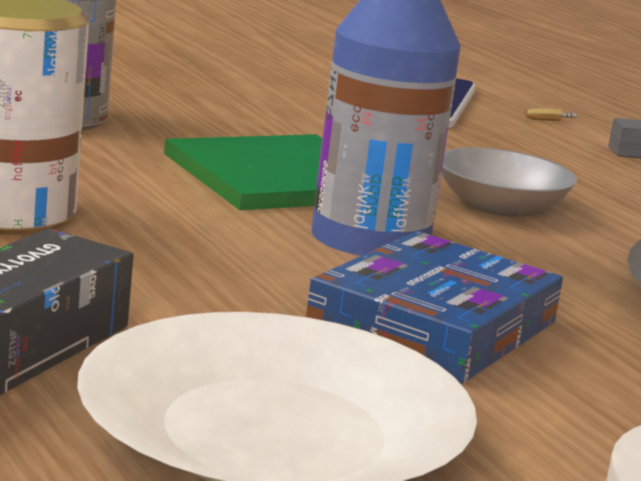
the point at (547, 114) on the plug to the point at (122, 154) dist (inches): 14.3
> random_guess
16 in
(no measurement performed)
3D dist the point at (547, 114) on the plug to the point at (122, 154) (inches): 14.3
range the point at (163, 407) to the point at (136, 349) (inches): 1.2
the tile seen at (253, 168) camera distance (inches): 33.8
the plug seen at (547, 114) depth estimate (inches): 43.2
